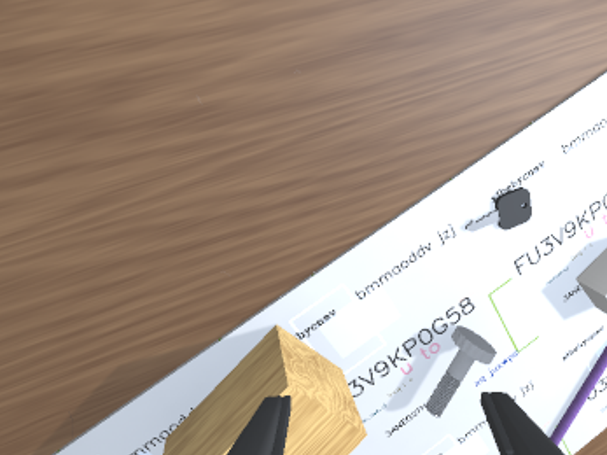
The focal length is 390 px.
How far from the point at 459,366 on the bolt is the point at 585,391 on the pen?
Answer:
Roughly 14.9 cm.
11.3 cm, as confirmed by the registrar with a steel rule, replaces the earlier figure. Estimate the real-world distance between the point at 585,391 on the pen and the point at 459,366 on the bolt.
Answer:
I get 11.3 cm.
